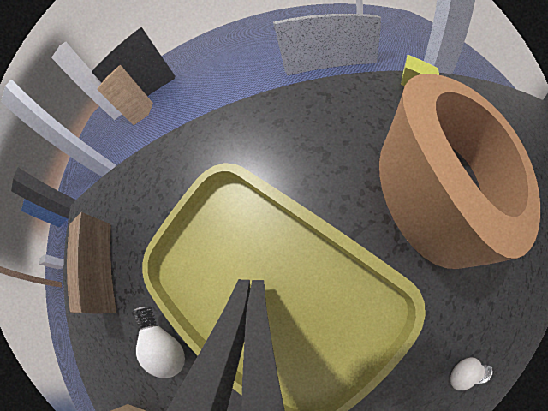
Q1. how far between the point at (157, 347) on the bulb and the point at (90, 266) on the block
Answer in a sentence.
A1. A straight line from the point at (157, 347) on the bulb to the point at (90, 266) on the block would be 10.2 cm long.

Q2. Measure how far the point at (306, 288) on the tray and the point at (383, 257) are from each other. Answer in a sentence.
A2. The distance from the point at (306, 288) on the tray to the point at (383, 257) is 4.4 cm.

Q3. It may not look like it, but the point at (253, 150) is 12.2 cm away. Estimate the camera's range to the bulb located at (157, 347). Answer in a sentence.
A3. The bulb located at (157, 347) is at a depth of 6.5 cm.

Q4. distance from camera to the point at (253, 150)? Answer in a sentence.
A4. The range from the camera to the point at (253, 150) is 12.2 cm.

